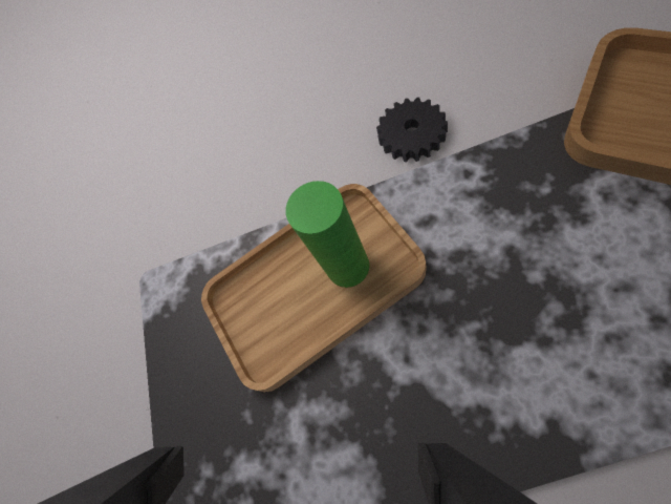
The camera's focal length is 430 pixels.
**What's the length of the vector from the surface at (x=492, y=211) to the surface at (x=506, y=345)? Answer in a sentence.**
The surface at (x=492, y=211) and the surface at (x=506, y=345) are 8.7 cm apart.

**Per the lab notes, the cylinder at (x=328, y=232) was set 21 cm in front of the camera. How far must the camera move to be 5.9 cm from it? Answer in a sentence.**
That comes to 15.1 cm.

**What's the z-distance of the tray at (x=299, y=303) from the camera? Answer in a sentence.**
The tray at (x=299, y=303) has a depth from the camera of 28.7 cm.

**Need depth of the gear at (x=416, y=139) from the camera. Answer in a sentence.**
In camera coordinates, the gear at (x=416, y=139) has a depth of 31.2 cm.

